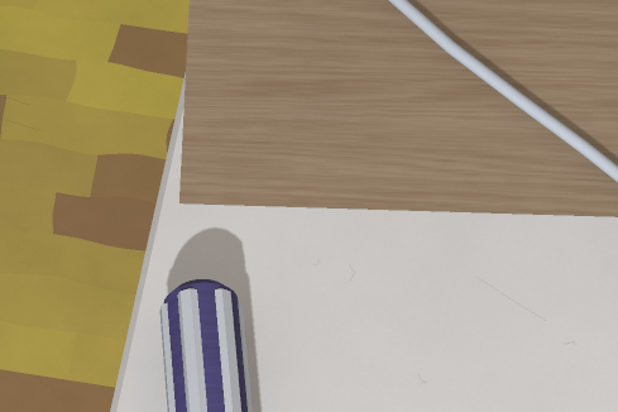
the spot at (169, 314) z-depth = 37.4 inches.
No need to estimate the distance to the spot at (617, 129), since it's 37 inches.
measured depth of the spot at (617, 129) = 37 inches.
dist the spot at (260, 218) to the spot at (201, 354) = 2.3 inches.
